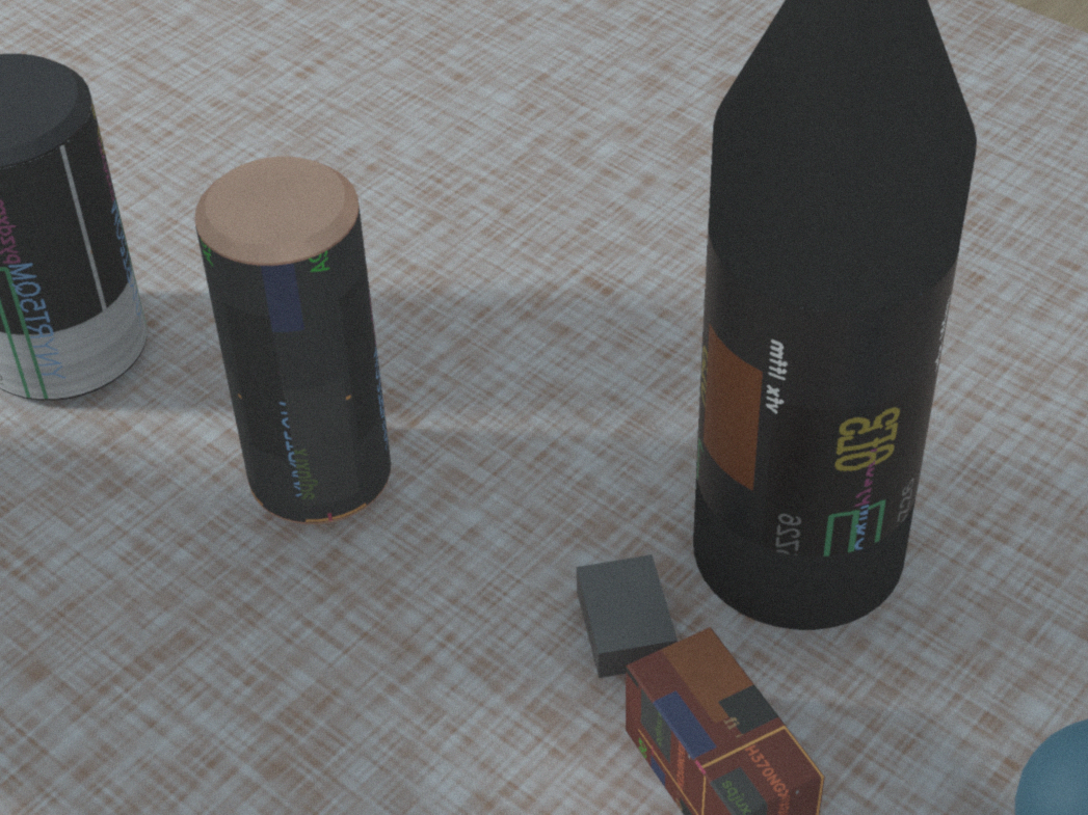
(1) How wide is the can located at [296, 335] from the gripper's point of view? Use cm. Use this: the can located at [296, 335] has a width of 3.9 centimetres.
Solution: 3.9 centimetres
